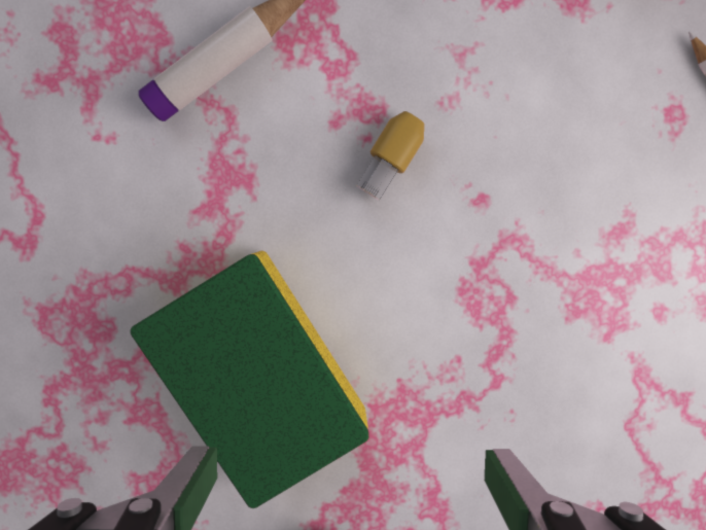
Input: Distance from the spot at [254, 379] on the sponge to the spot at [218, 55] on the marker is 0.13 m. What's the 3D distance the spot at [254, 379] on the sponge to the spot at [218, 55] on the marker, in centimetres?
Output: 13 cm
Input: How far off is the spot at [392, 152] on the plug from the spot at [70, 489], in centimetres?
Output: 21.2 cm
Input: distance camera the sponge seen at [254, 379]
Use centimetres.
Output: 18.6 cm
